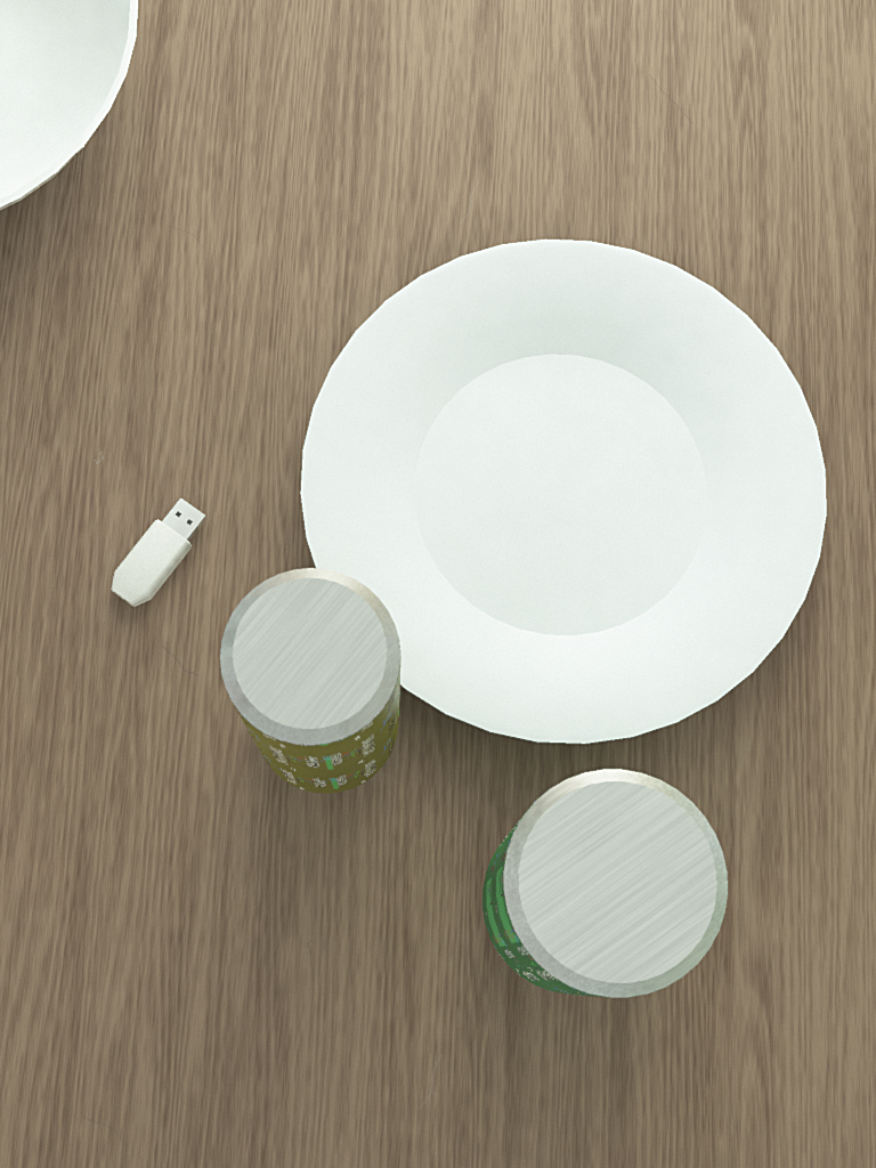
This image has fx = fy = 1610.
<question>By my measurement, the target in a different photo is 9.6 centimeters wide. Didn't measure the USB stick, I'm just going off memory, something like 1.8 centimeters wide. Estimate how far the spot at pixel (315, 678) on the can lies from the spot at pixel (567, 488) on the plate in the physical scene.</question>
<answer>about 18.6 centimeters</answer>
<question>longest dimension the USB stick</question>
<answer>about 4.4 centimeters</answer>
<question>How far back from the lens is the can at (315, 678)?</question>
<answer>about 46.8 centimeters</answer>
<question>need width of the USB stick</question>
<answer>about 1.7 centimeters</answer>
